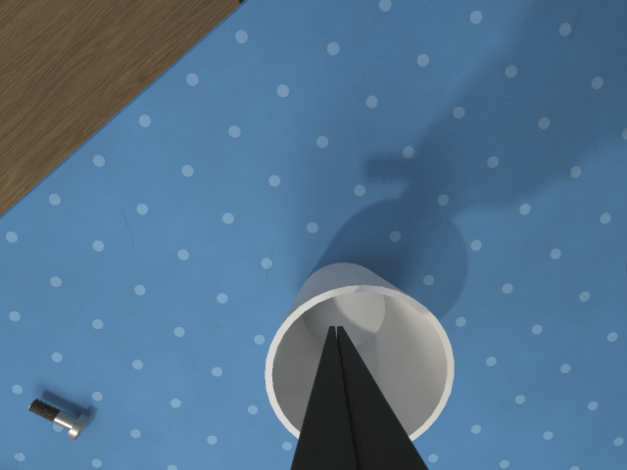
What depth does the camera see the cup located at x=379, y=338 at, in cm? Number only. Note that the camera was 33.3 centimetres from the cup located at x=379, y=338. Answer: 33.3
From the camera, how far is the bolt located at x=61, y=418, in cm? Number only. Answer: 34.1
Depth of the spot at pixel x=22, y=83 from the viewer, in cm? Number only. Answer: 135.8
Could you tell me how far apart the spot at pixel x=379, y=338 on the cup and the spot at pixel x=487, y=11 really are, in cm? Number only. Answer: 26.4
